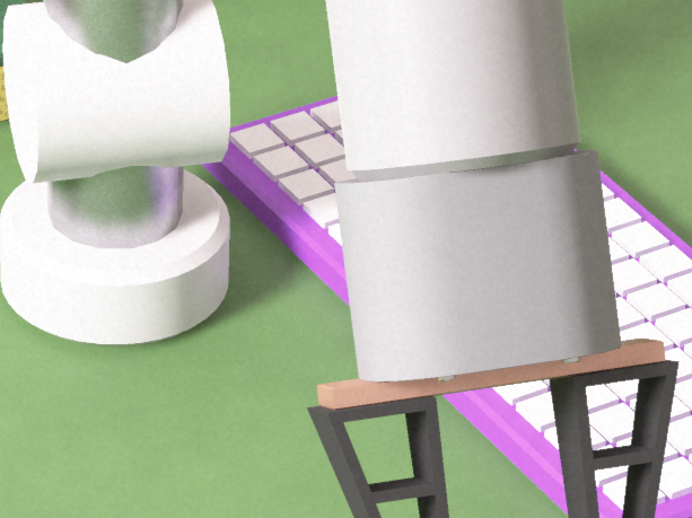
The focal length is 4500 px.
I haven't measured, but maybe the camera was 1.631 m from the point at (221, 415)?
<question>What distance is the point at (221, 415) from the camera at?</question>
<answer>1.675 m</answer>
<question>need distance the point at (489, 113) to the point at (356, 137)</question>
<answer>0.039 m</answer>
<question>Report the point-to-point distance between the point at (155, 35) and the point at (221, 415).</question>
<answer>0.144 m</answer>
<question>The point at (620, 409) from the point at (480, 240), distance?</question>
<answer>0.493 m</answer>
